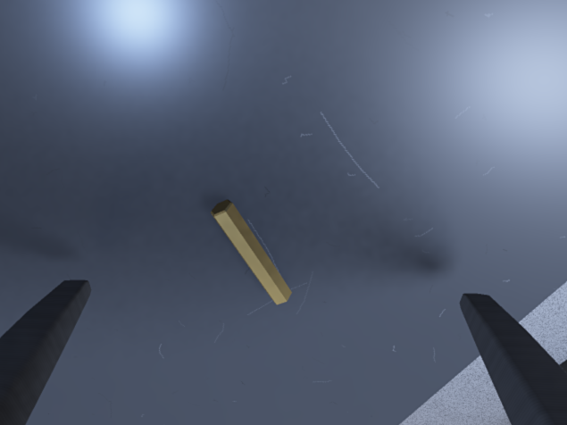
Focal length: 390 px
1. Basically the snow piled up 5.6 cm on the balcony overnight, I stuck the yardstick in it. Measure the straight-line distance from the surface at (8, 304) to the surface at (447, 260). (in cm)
14.6 cm
